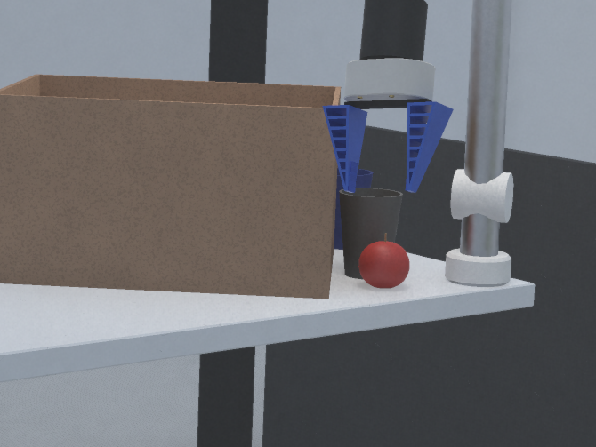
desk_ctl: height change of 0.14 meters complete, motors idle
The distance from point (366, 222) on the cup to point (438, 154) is 0.69 meters.
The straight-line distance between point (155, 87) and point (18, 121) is 0.32 meters.
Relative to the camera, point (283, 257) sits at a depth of 2.02 meters.
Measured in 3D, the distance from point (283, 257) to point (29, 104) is 0.34 meters.
